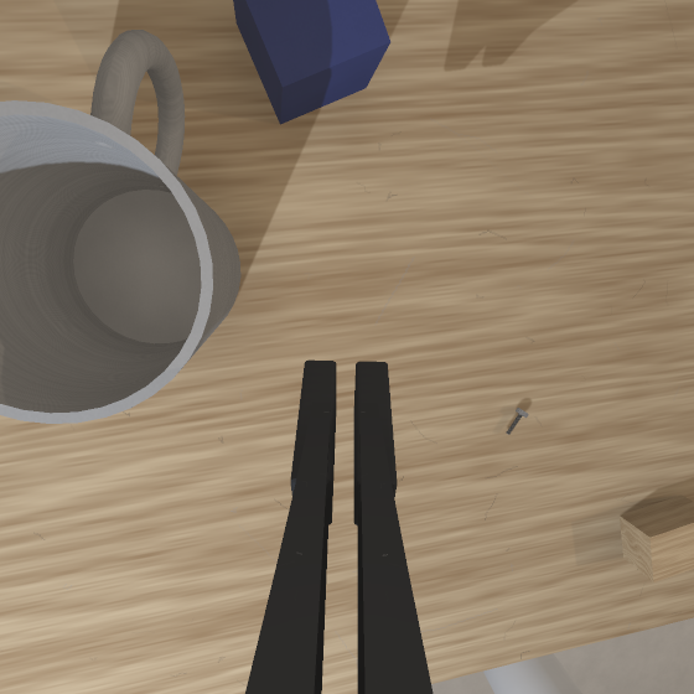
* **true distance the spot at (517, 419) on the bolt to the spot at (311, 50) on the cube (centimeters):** 21.2
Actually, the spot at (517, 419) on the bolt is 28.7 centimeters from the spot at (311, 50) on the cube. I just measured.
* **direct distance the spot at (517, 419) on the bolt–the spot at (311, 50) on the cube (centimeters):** 28.7
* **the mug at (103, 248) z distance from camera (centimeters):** 27.7
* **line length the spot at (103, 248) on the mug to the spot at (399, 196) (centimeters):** 19.7
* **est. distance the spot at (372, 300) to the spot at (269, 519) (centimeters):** 18.3
